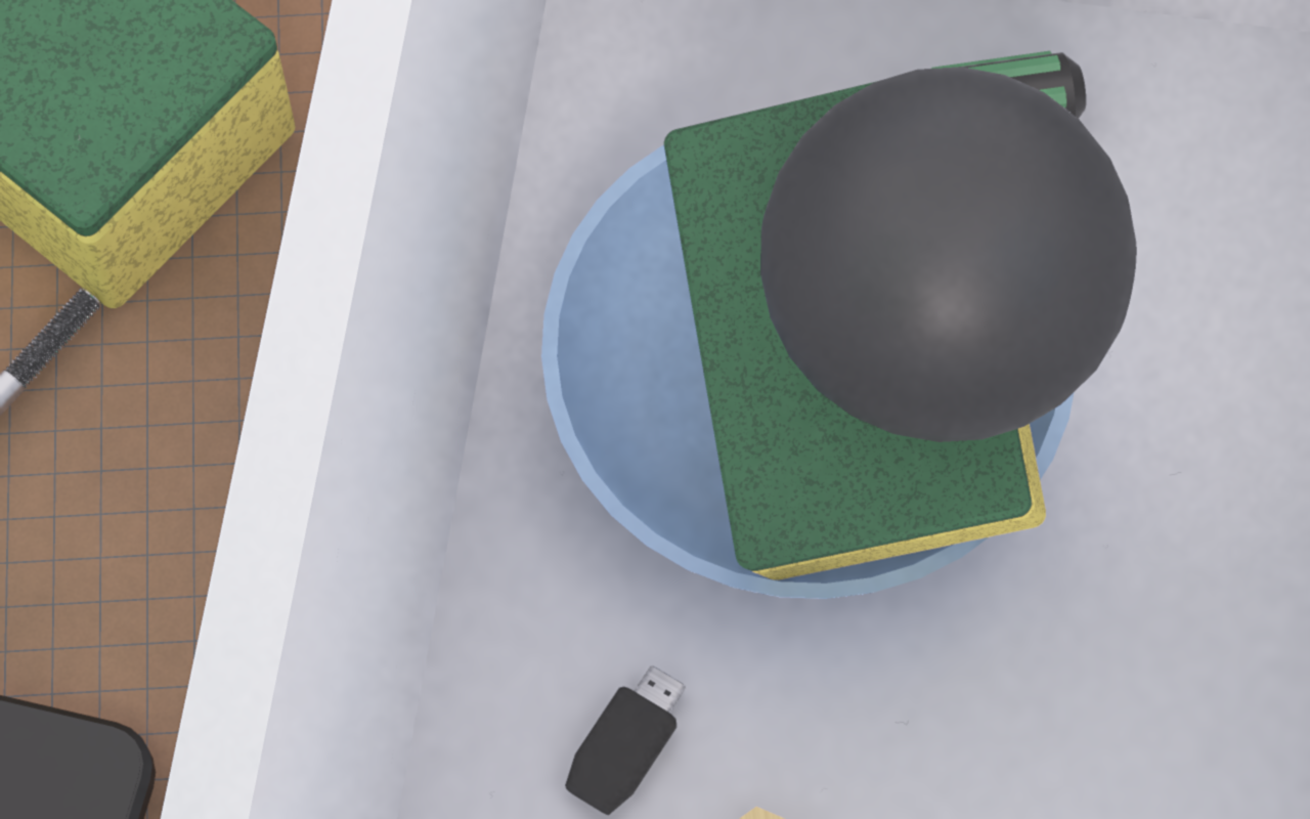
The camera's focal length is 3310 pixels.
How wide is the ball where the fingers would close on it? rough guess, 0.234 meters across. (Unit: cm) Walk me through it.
Depth ≈ 56.5 cm
Endpoints: (812, 384), (1083, 124)
Size in the image = √((1083 − 812)² + (384 − 124)²) = 376 px
Actual size = depth × size in the image ÷ focal length = 56.5 × 376 ÷ 3310 = 6.4 cm
